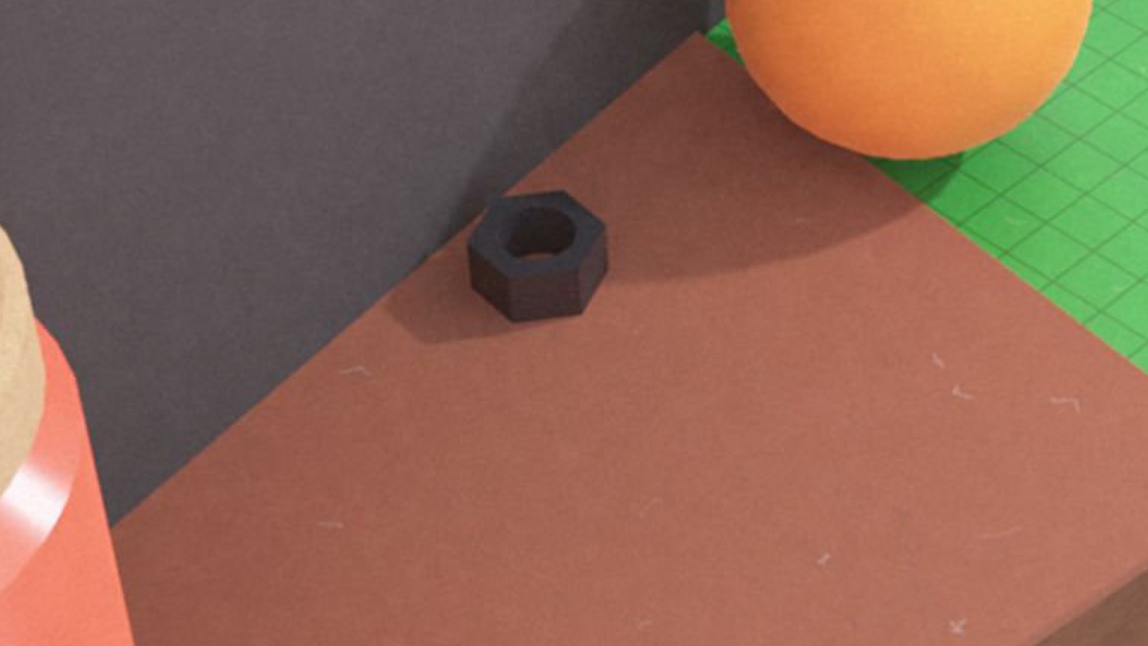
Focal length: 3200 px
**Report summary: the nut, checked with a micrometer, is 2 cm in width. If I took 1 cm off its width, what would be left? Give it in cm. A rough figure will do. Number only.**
1

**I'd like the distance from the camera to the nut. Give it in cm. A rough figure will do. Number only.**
47

